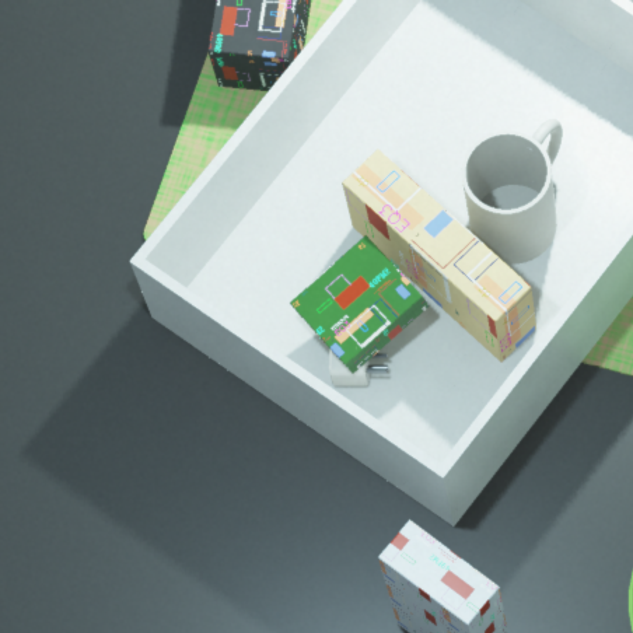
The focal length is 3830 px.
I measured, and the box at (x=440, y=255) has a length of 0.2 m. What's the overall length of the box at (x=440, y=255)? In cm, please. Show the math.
Actual size = 20.0 cm (as stated)
Answer: 20.0 cm
